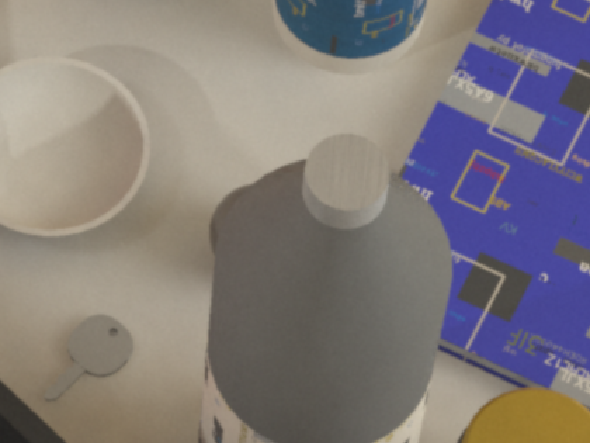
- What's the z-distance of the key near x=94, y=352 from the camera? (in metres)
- Depth: 1.81 meters.
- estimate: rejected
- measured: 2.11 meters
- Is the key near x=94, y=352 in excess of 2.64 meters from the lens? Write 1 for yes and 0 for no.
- 0
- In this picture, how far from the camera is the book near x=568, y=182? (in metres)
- The depth is 2.15 meters.
